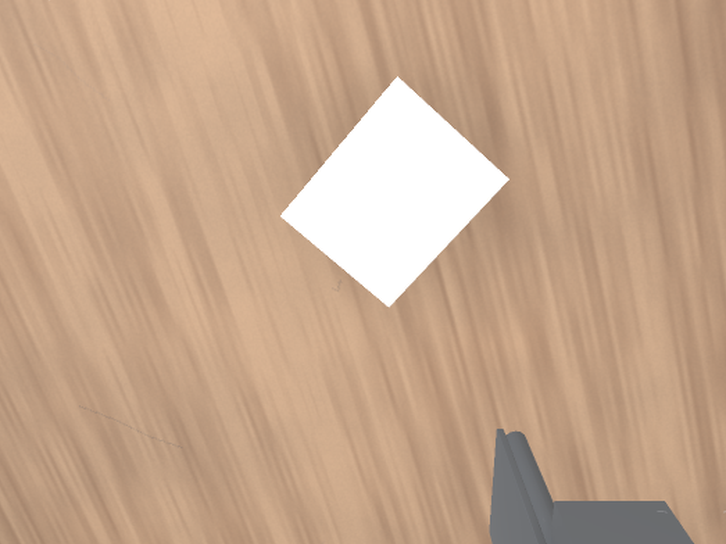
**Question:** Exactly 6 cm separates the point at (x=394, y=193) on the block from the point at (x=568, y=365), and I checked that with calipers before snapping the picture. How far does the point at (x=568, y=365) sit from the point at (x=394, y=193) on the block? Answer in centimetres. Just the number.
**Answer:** 6

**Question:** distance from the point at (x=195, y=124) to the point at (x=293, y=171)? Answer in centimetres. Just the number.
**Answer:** 2.2

